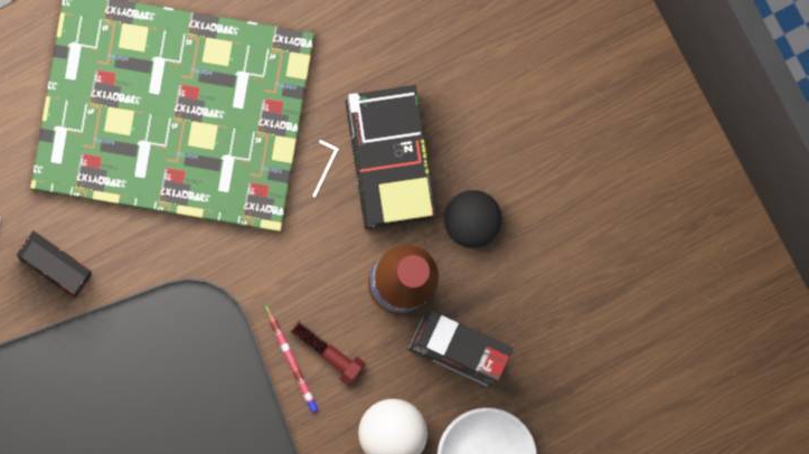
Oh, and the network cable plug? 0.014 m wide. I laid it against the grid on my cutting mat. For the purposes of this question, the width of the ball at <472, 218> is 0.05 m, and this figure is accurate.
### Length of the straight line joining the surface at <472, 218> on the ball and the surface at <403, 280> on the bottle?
Roughly 0.18 m

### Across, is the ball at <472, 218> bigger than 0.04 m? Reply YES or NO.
YES

